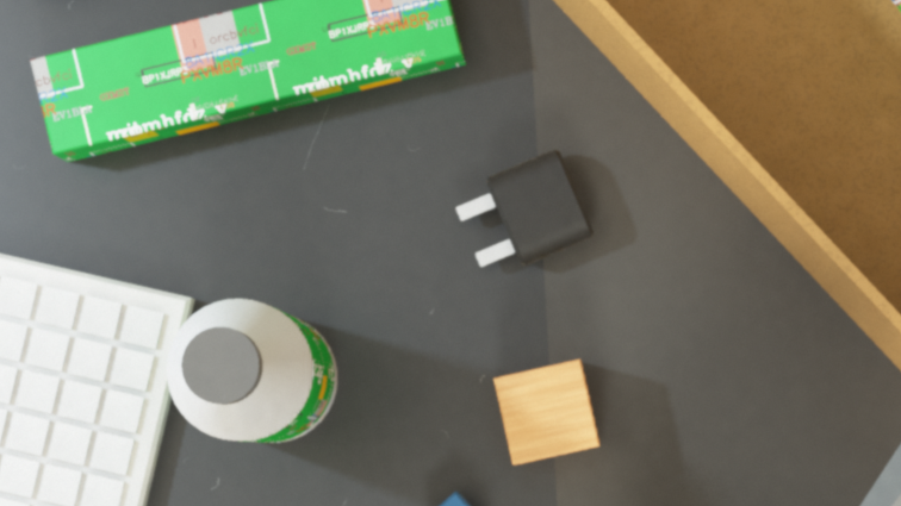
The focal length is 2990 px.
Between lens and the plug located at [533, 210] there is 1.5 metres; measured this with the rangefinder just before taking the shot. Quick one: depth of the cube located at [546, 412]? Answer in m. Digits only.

1.48

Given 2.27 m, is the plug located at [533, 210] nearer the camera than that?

yes

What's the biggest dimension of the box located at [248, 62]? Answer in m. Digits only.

0.21

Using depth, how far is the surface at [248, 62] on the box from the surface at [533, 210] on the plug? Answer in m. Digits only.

0.16

